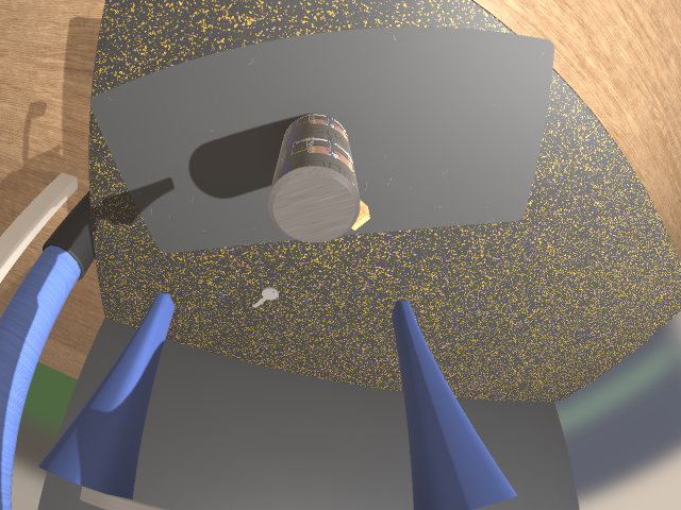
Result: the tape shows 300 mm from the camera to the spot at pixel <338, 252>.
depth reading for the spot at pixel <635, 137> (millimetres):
860
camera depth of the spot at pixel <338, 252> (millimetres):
300
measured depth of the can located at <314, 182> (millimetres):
149
